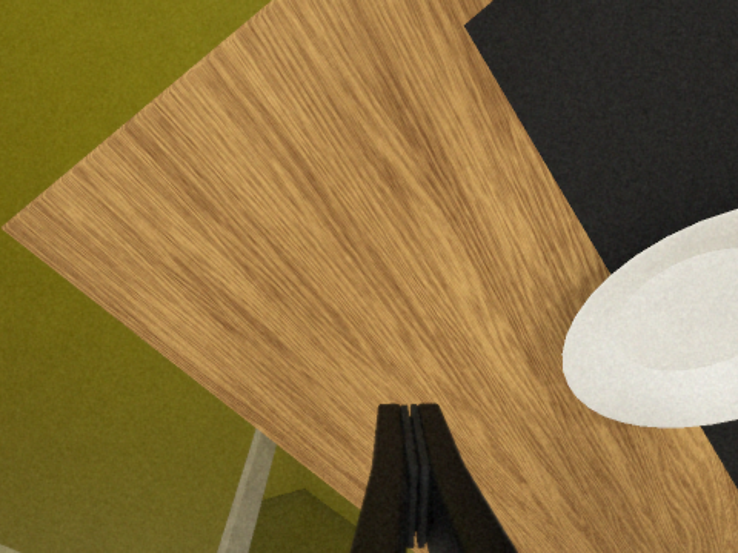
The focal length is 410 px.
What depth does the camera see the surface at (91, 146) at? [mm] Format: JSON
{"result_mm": 1199}
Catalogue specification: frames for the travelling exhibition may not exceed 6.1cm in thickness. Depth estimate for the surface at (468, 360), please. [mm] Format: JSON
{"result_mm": 285}
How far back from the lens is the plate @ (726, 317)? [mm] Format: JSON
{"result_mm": 244}
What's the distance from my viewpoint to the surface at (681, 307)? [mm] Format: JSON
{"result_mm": 242}
